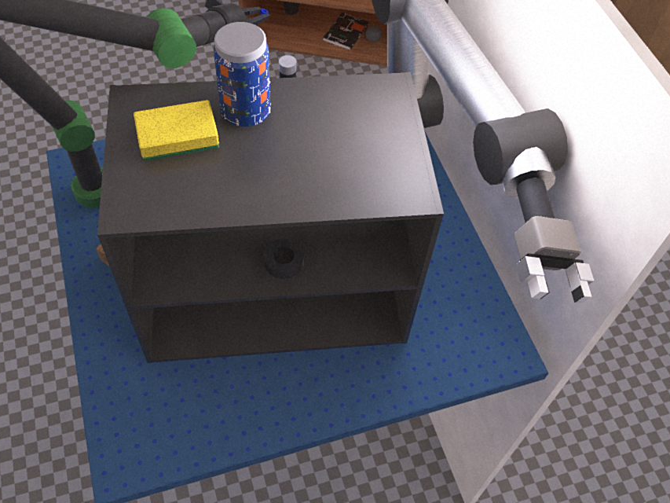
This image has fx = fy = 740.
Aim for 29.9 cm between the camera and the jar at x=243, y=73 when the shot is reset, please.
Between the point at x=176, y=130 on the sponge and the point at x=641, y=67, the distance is 60.4 cm.
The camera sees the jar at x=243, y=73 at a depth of 96.1 cm.
